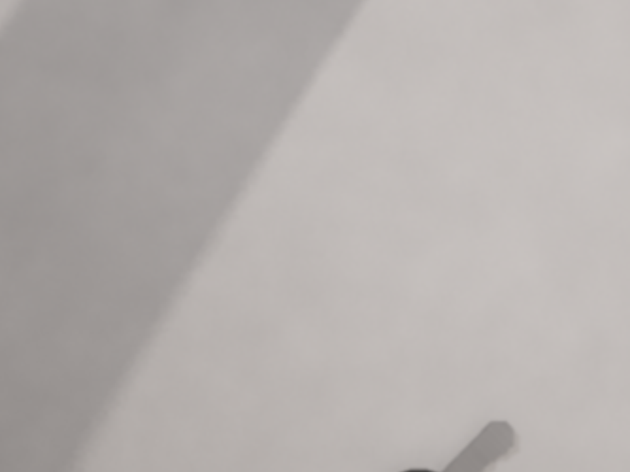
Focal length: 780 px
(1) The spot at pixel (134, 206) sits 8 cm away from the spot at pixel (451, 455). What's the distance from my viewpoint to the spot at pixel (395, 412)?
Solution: 16 cm
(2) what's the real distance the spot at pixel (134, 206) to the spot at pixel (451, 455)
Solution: 8 cm
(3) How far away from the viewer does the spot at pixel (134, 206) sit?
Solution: 16 cm
